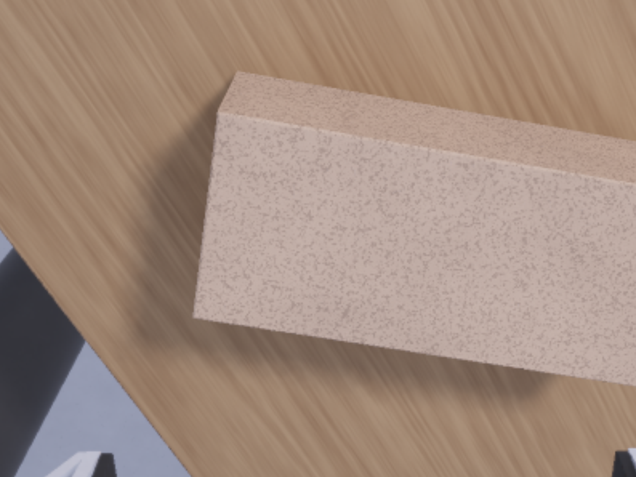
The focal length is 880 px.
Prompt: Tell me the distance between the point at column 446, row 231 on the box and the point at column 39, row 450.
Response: 54.1in

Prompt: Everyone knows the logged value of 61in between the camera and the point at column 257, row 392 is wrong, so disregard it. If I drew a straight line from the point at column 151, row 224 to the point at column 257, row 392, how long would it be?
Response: 3.6in

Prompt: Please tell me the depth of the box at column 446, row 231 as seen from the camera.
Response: 11.8in

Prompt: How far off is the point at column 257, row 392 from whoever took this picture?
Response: 15.5in

